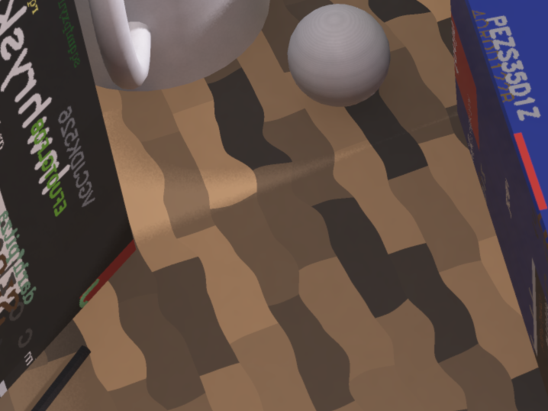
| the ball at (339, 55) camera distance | 665 millimetres. |
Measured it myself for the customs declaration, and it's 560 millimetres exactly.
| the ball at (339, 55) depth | 560 millimetres. |
